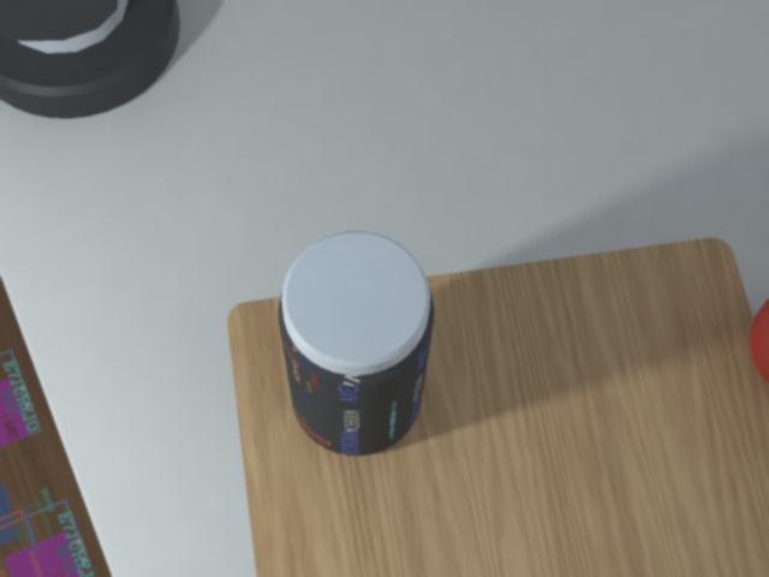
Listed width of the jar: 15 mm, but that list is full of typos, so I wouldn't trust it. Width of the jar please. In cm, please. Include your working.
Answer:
Distance from the camera ≈ 57.9 cm
Endpoints: (282, 343), (429, 343)
Size in pixels = 429 - 282 = 147 px
Focal length ≈ 1200 px
True size = distance from the camera * size in pixels / focal length = 57.9 * 147 / 1200 = 7.1 cm
